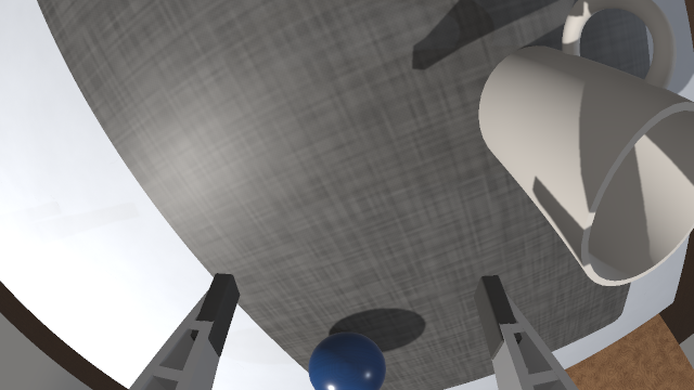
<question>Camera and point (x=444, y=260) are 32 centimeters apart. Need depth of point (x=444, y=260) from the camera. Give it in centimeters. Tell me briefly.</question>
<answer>Using the given value, 32 centimeters.</answer>
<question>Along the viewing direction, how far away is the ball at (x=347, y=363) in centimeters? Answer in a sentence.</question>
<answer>It's 31.4 centimeters away.</answer>
